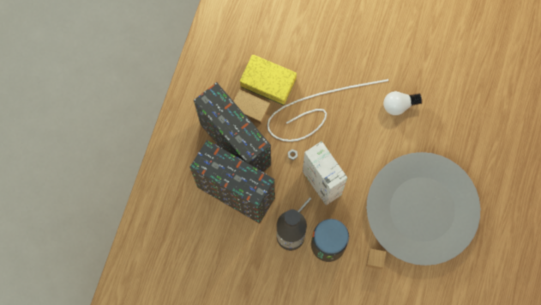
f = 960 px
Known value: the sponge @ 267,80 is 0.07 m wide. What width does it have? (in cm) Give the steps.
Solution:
Real size ≈ 7.0 cm (given)
So the width is 7.0 cm.
